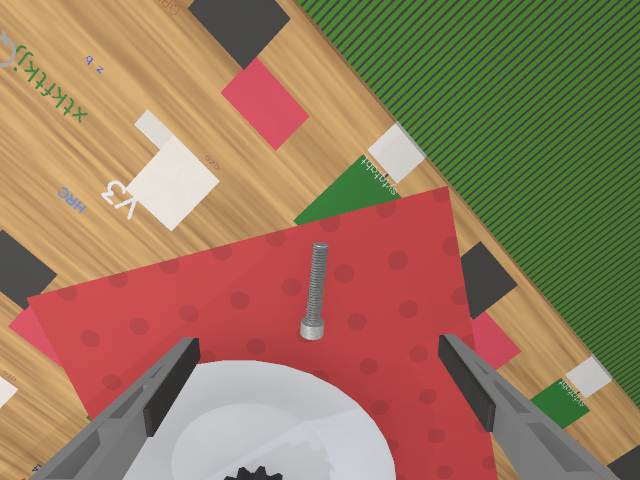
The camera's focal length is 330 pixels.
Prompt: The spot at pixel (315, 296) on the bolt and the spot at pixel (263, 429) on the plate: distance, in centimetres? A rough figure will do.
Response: Just about 9cm.

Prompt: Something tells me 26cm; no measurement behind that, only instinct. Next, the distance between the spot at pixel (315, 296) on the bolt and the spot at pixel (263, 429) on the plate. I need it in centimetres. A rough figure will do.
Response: That's roughly 9cm.

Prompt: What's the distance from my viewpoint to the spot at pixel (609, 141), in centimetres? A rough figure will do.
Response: About 74cm.

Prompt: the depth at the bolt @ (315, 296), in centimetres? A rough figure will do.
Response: It's about 17cm away.

